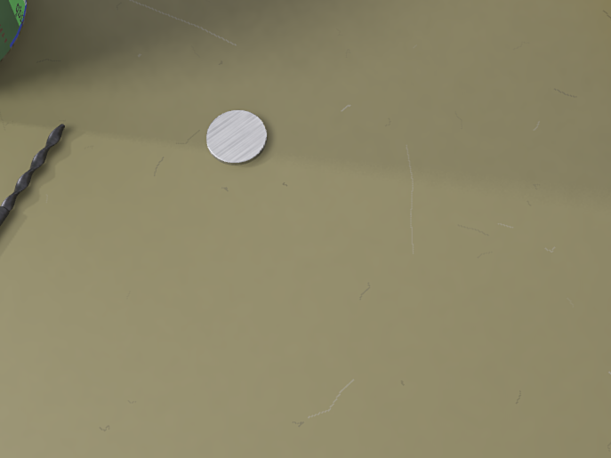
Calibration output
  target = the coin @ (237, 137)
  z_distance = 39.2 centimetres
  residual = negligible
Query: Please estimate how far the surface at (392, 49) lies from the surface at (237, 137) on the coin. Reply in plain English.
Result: I get 5 centimetres.
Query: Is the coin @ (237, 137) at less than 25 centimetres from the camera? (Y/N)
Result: N
